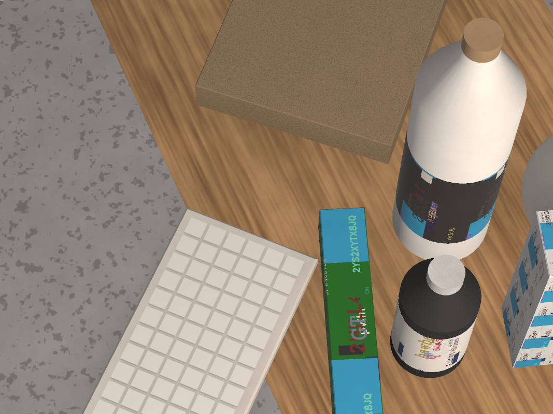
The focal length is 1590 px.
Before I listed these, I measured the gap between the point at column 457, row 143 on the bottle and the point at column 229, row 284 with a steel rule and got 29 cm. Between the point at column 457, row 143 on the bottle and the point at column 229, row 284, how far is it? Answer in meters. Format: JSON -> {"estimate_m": 0.29}
